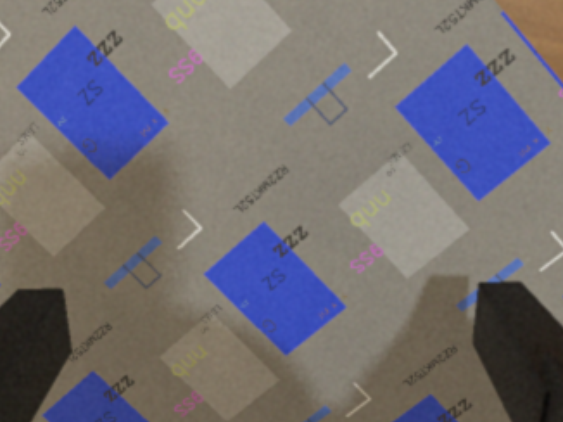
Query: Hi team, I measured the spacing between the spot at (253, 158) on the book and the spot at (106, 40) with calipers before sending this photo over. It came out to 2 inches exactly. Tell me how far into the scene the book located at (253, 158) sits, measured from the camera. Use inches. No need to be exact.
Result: 7
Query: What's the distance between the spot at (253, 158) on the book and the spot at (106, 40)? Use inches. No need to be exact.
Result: 2
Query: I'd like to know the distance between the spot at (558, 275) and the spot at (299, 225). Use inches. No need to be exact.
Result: 3
